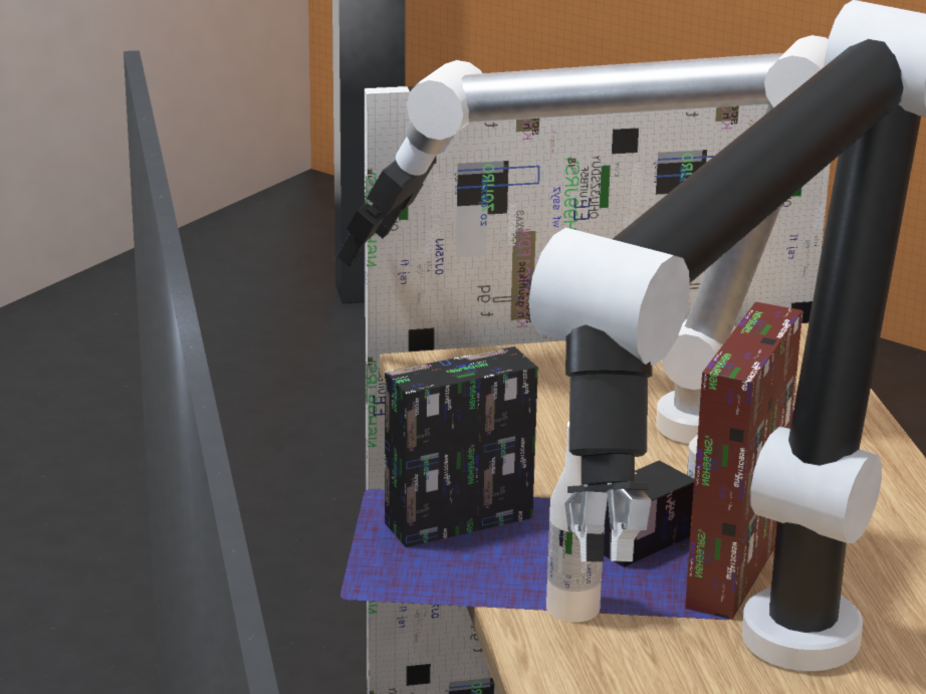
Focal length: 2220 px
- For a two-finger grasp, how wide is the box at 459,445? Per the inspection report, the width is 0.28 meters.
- 0.28 meters.
